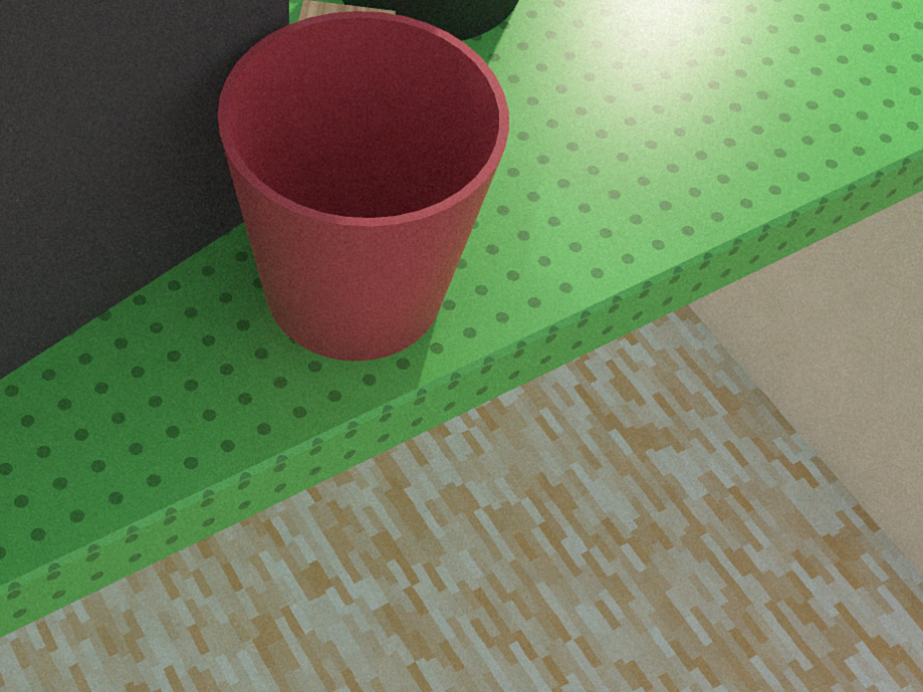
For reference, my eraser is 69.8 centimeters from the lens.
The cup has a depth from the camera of 52.9 centimeters.
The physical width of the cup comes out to 8.1 centimeters.
